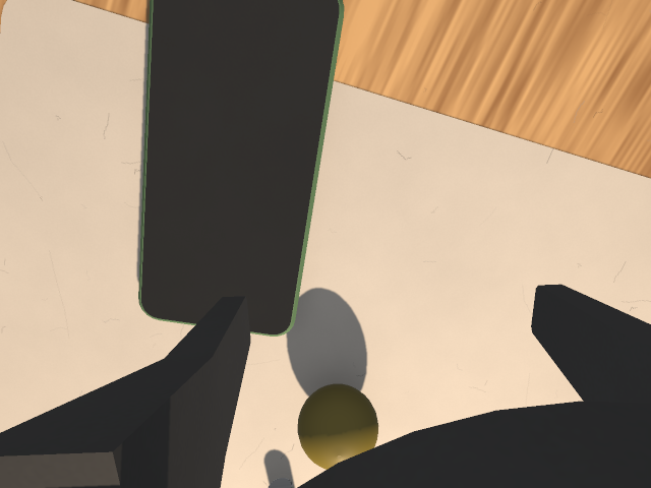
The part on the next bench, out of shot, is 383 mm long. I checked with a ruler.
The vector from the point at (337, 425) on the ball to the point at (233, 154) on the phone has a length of 129 mm.
